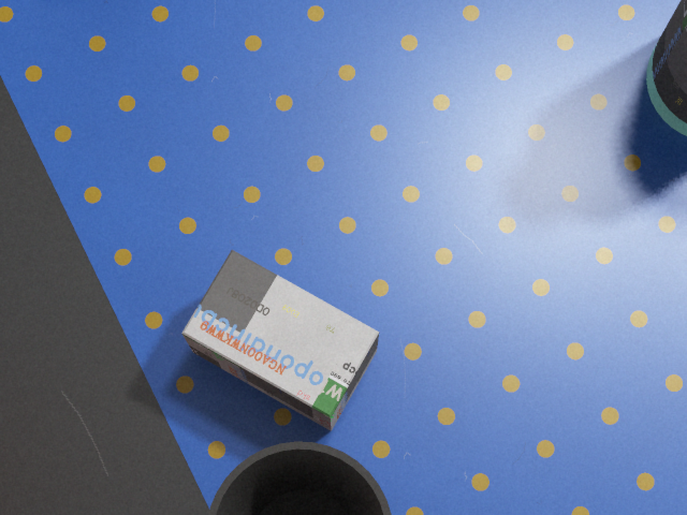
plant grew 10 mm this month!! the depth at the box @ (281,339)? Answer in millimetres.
About 671 mm from the camera.
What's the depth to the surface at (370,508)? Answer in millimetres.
657 mm.
